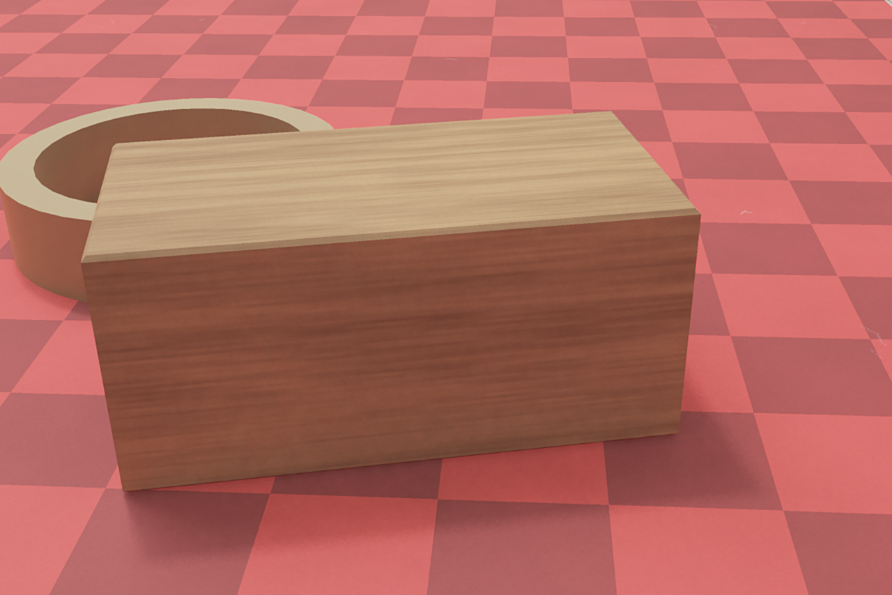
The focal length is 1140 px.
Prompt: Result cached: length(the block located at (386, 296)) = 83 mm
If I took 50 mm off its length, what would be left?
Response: 33 mm

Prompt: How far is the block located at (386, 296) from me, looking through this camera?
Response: 155 mm

